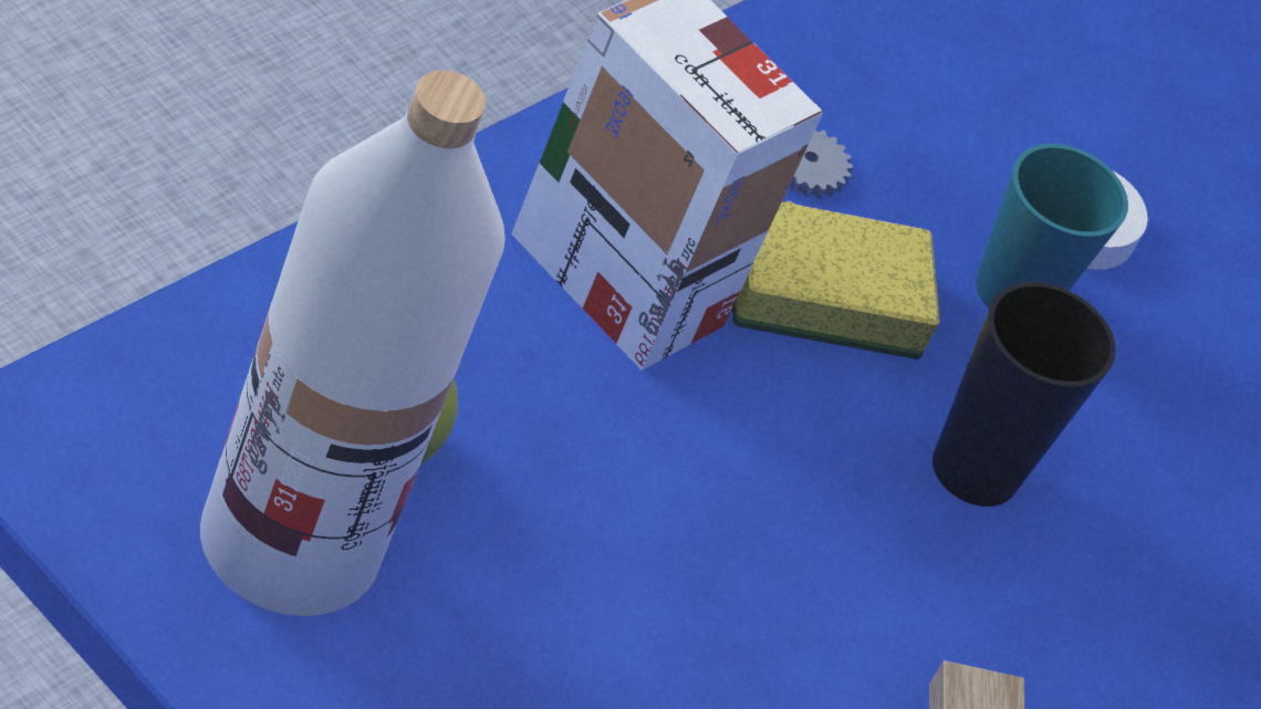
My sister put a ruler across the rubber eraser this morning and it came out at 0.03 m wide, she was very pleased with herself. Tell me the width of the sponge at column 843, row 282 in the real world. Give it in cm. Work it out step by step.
Depth ≈ 199.7 cm
Opposite edges: (753, 263), (937, 298)
Size in the image = √((937 - 753)² + (298 - 263)²) = 187 px
Focal length ≈ 3820 px
Real size = depth × size in the image / focal length = 199.7 × 187 / 3820 = 9.8 cm
